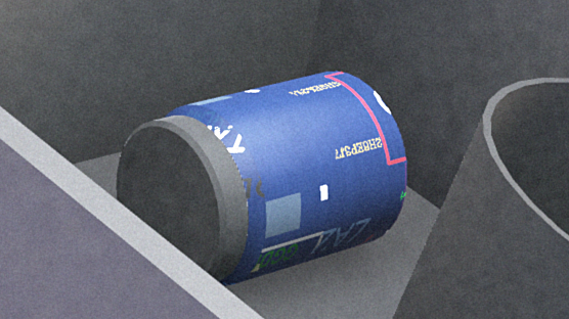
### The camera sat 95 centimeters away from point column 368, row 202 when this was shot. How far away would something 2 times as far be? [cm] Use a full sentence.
Going by the figure you gave, it's 190 cm.

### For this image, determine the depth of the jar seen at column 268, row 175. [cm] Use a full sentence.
Measured from the camera, the jar seen at column 268, row 175 is 91.2 cm away.

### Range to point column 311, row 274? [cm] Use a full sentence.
The camera is separated from point column 311, row 274 by 97.3 cm.

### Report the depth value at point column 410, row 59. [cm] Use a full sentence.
The z-distance from the camera to point column 410, row 59 is 103.7 cm.

